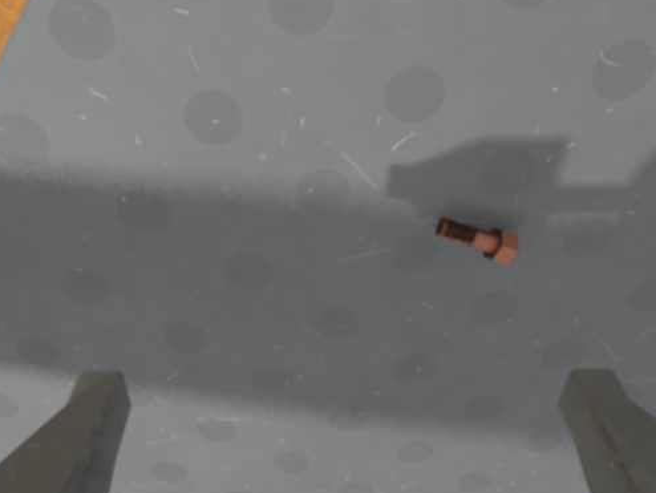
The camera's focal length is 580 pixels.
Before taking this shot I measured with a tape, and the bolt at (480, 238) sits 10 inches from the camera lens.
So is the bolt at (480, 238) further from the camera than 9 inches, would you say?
yes
